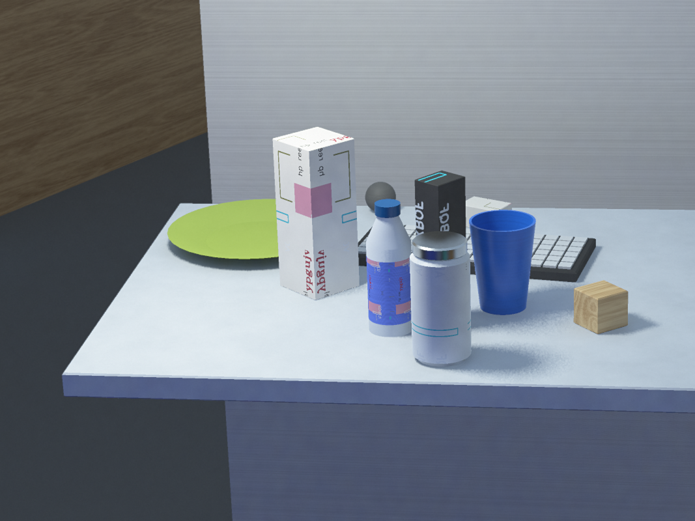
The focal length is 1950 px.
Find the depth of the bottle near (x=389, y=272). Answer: about 2.25m
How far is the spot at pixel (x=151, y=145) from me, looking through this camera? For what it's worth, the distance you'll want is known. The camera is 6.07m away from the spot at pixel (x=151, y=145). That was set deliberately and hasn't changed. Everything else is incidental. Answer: 6.07m
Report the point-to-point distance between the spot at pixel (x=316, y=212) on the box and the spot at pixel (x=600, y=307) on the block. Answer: about 0.37m
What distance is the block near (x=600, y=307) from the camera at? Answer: about 2.25m
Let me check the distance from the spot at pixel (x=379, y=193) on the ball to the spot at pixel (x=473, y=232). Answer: about 0.39m
